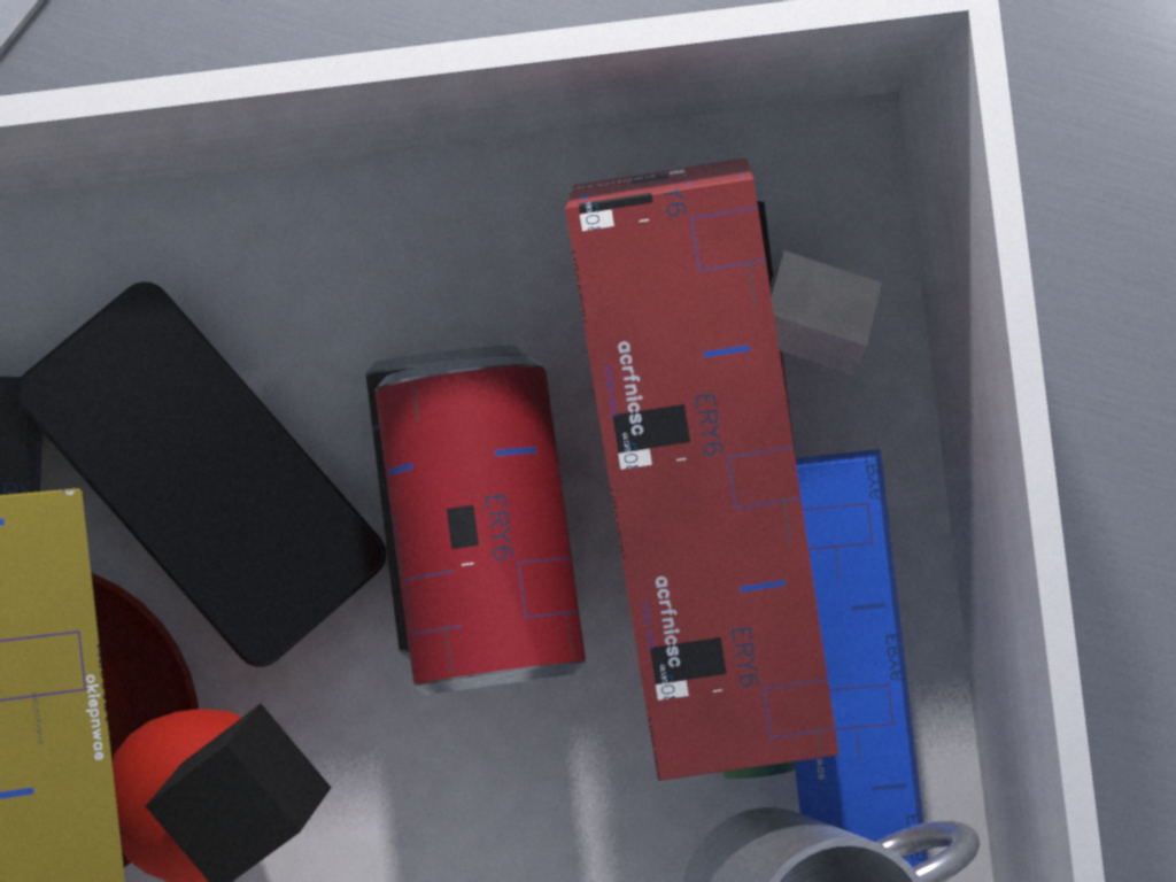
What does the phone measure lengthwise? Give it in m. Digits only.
0.156
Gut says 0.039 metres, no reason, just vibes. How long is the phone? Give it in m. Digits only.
0.156
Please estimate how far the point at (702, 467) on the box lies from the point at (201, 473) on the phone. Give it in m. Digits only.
0.247
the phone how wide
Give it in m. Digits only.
0.075
